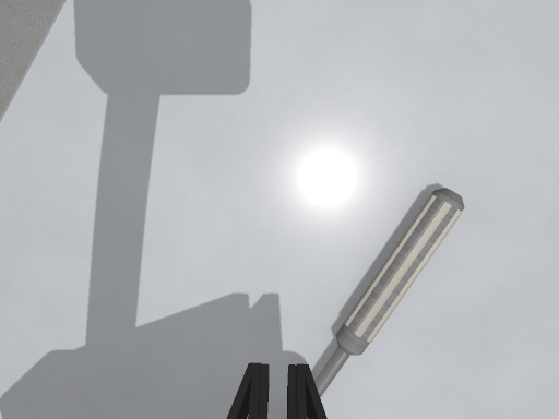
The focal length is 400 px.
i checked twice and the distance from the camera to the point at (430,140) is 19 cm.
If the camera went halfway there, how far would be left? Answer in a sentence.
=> It works out to 9.5 cm.
